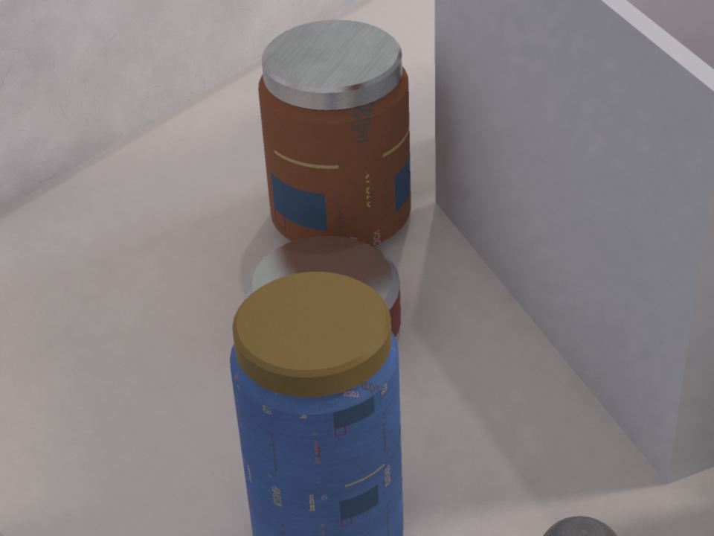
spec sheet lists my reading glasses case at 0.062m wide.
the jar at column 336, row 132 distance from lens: 0.76m
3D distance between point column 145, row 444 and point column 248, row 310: 0.16m
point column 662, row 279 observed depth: 0.62m
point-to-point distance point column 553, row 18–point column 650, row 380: 0.18m
